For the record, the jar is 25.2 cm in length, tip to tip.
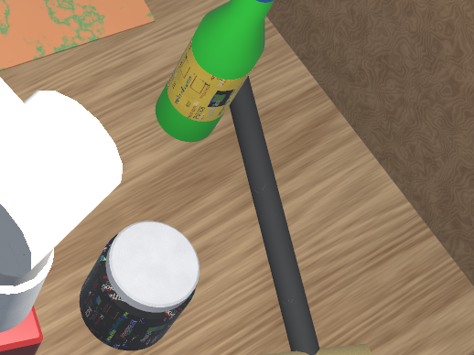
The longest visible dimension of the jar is 25.2 cm.
